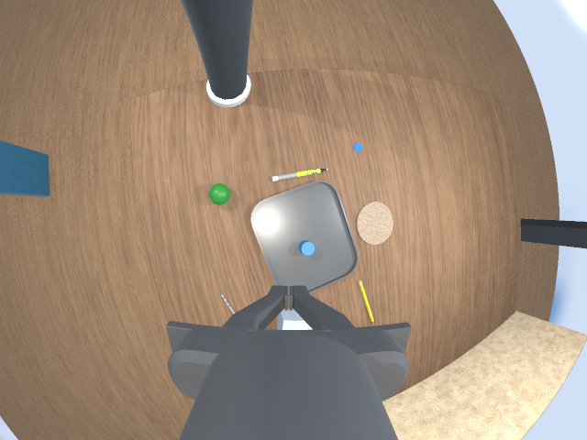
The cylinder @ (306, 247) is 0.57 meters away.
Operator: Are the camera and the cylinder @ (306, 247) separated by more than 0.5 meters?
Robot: Yes
